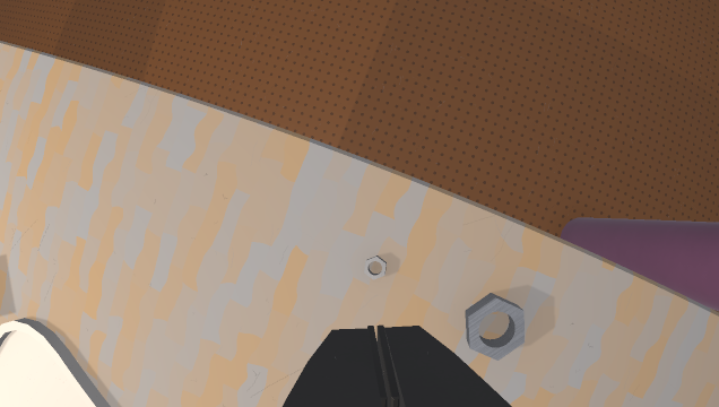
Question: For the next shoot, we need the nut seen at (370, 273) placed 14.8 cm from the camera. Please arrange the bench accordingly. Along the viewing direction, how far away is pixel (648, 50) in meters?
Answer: 0.768

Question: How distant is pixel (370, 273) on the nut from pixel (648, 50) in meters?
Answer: 0.912

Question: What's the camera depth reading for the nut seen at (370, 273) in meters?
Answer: 0.201

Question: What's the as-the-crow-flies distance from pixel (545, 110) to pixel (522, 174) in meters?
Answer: 0.137

